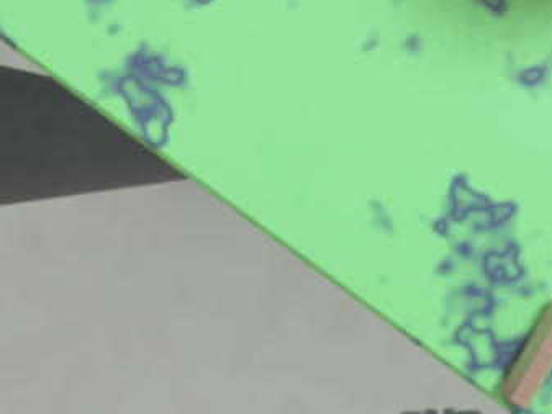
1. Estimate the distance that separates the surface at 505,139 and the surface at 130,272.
About 1.011 m, straight-line.
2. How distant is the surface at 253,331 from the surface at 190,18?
Around 0.964 m, point to point.
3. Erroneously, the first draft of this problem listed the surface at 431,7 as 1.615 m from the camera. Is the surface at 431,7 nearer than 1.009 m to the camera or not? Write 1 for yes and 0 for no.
1
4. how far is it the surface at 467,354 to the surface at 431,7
Roughly 0.099 m in a straight line.
